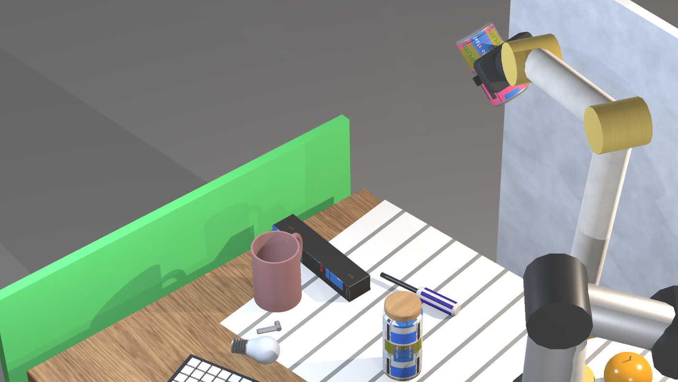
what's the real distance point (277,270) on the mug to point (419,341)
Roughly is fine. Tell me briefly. It comes to 0.3 m.
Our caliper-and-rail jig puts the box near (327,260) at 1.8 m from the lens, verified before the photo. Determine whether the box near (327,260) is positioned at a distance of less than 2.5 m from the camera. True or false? true
